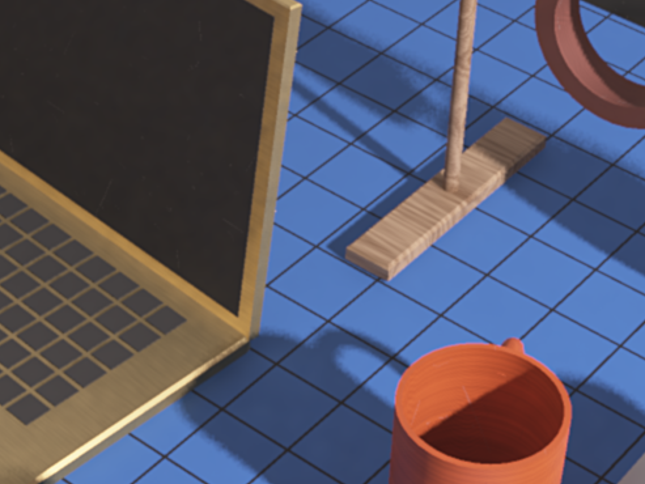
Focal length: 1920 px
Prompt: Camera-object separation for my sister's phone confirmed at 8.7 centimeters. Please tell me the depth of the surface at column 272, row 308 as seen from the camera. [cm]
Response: It's roughly 105.8 centimeters from the lens.

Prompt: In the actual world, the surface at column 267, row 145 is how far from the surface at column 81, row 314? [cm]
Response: Looks like 15.5 centimeters.

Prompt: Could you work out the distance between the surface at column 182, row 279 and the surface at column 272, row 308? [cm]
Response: Approximately 5.3 centimeters.

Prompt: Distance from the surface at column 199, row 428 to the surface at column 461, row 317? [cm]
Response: Somewhere around 16.5 centimeters.

